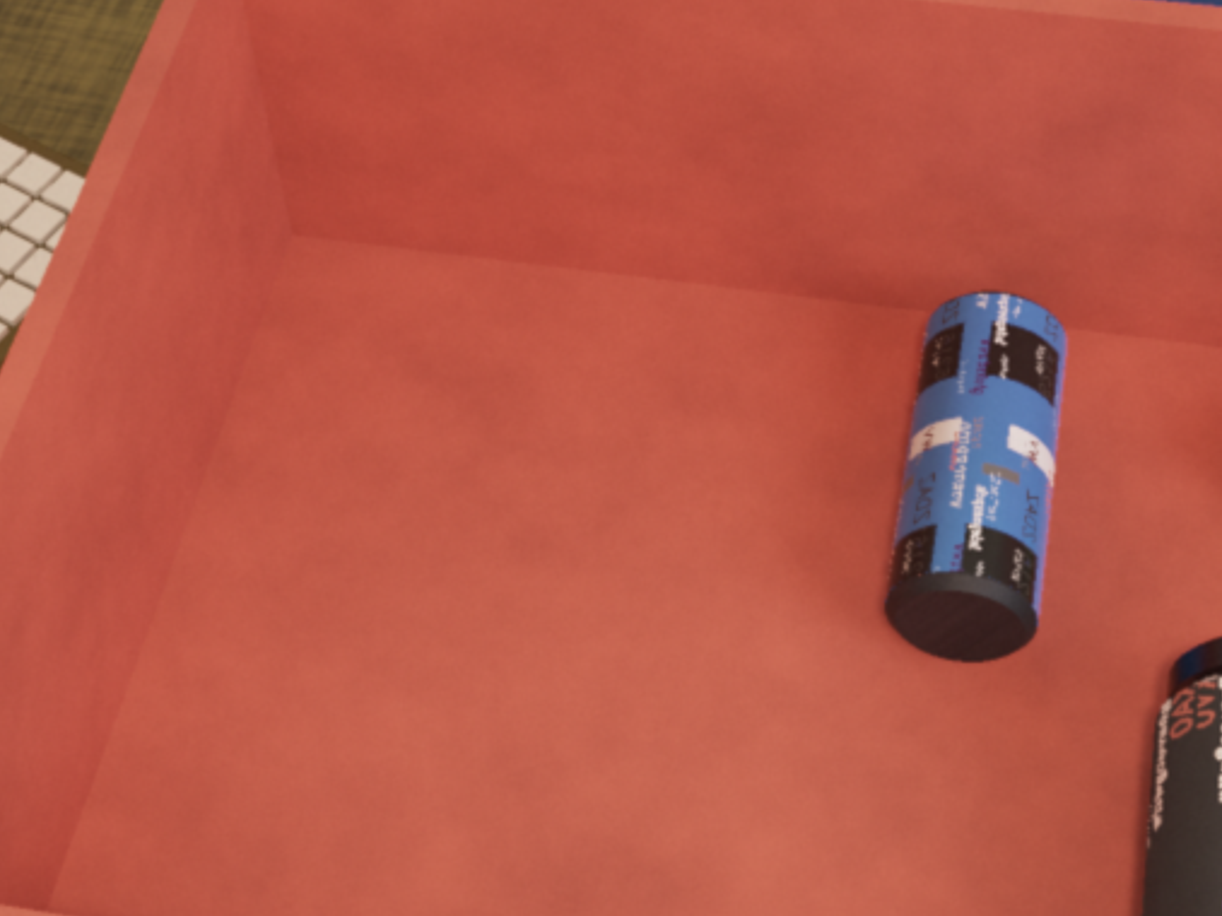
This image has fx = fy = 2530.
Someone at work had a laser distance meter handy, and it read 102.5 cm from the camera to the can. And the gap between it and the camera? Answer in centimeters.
102.5
